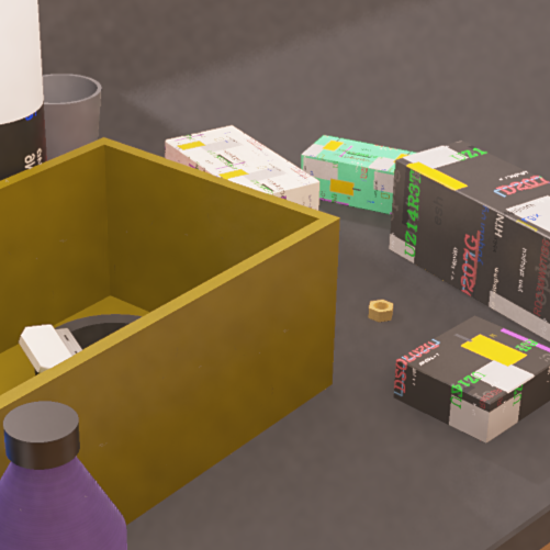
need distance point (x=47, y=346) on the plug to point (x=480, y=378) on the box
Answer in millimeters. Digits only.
270
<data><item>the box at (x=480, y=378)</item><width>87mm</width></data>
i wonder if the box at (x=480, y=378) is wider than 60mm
Yes
